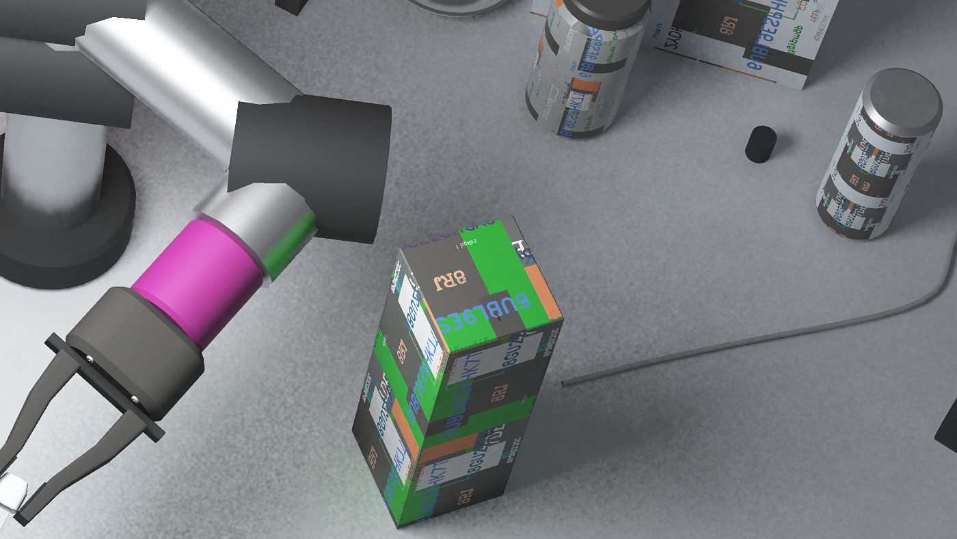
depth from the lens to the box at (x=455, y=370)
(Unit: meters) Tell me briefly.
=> Depth: 2.01 m.
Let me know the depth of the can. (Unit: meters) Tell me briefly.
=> Around 2.25 m.
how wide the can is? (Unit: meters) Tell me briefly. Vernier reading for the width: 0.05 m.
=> 0.05 m wide.
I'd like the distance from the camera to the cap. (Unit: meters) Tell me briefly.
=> That's 2.25 m.
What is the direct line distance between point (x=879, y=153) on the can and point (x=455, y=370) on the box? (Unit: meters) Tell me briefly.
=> 0.37 m
